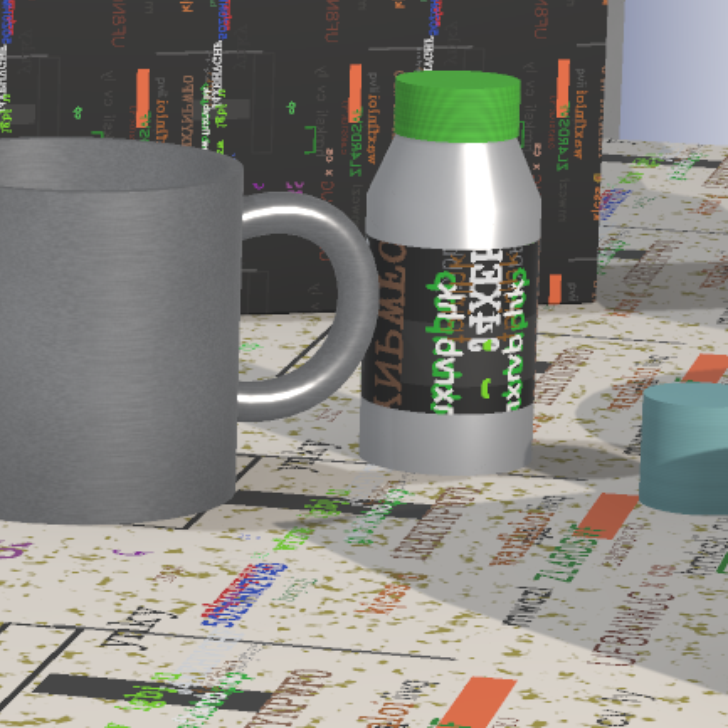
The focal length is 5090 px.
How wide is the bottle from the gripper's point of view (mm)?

Roughly 39 mm

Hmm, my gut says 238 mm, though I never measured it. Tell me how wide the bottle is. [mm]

Roughly 39 mm

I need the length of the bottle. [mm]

Roughly 97 mm

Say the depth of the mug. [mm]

Roughly 1156 mm

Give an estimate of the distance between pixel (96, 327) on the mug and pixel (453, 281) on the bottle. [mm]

Roughly 103 mm

